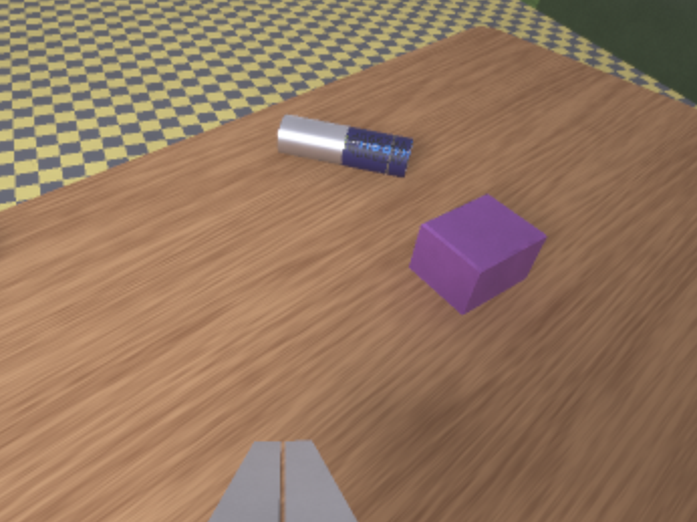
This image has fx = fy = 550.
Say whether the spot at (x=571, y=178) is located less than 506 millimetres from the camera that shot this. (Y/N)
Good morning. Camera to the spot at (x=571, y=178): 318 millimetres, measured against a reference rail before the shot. Y
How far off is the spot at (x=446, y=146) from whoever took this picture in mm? 328 millimetres
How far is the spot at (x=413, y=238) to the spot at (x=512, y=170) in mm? 88 millimetres
